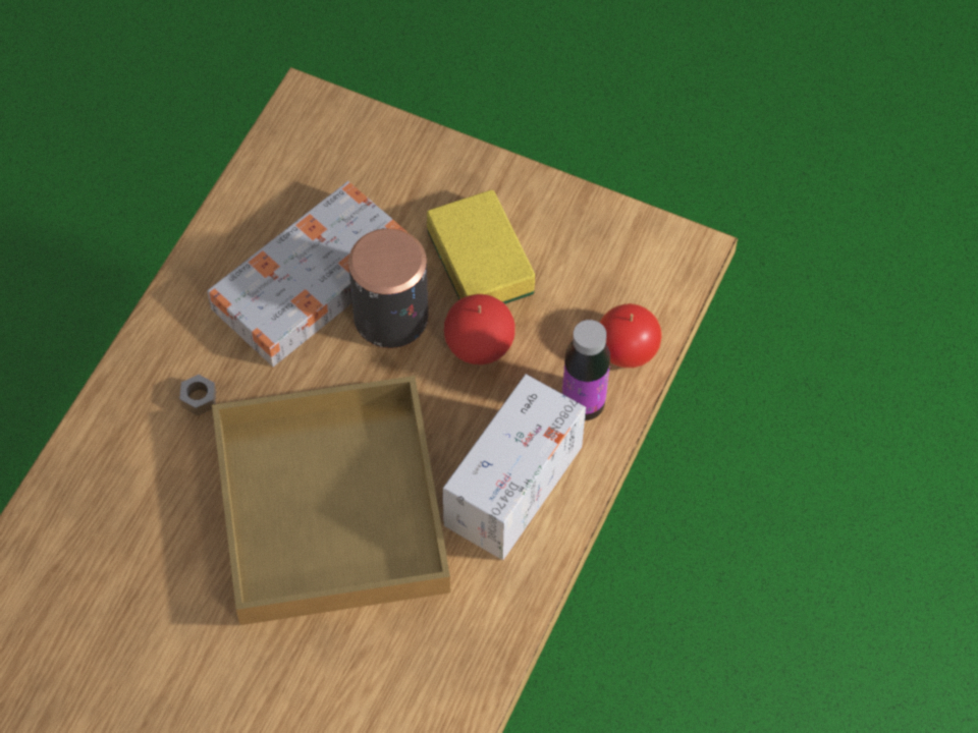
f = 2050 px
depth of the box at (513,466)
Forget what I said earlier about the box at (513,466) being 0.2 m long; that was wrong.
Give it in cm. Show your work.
Actual size ≈ 16.0 cm
Edge pixels: (464, 537), (562, 395)
Size in the image = √((562 - 464)² + (537 - 395)²) = 173 px
Distance = focal length · actual size / size in the image = 2050 · 16.0 / 173 = 189.6 cm
